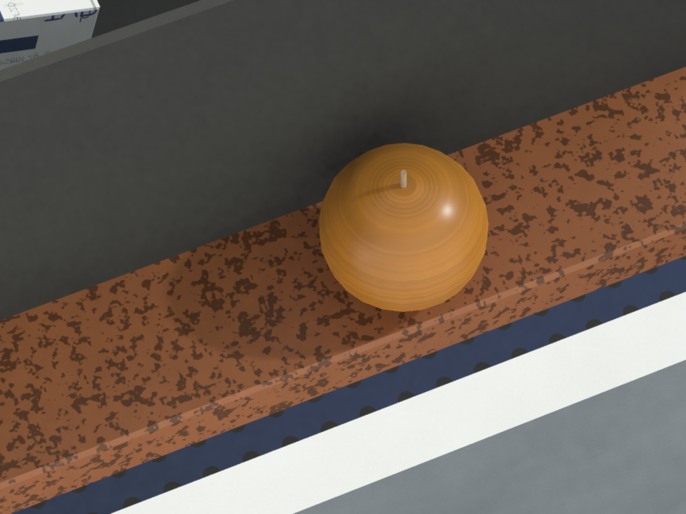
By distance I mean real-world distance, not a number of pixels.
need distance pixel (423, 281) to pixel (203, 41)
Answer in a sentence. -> As the crow flies, pixel (423, 281) to pixel (203, 41) is 146 millimeters.
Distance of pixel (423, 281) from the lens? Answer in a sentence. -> Pixel (423, 281) has a depth from the camera of 1018 millimeters.
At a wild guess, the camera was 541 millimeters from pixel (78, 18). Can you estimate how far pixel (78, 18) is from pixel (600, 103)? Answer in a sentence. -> In the real scene, pixel (600, 103) and pixel (78, 18) are separated by 248 millimeters, point to point.
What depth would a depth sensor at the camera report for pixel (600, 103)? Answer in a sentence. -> The scene depth at pixel (600, 103) is 1120 millimeters.
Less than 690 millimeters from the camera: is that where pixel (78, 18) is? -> no
